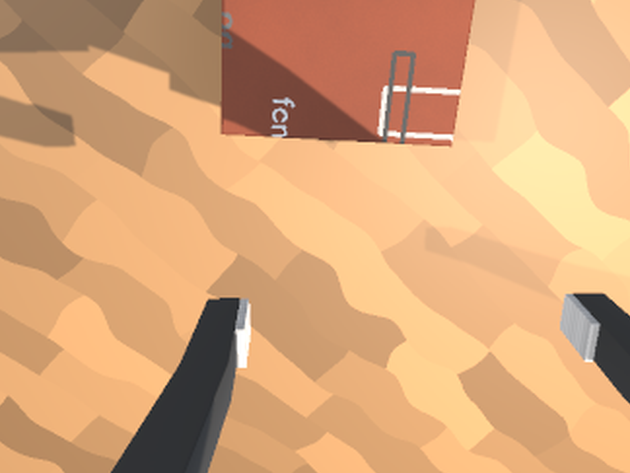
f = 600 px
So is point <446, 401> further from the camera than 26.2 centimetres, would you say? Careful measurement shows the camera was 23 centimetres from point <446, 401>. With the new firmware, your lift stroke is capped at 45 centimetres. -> No
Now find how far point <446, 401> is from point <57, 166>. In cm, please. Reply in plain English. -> A straight line from point <57, 166> to point <446, 401> would be 16 centimetres long.
